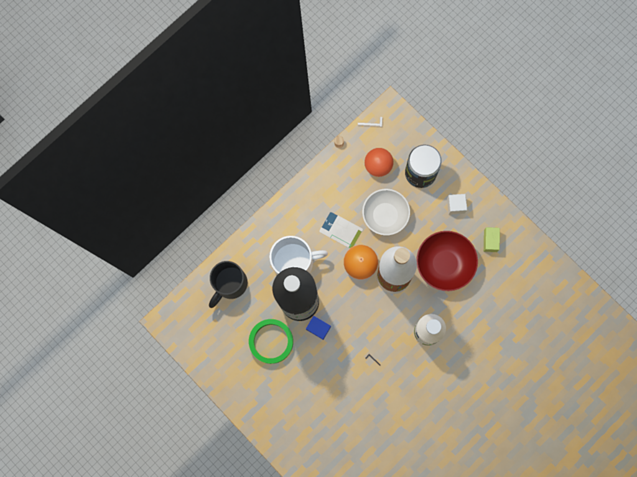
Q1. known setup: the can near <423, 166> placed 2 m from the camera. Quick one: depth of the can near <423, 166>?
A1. 2 m

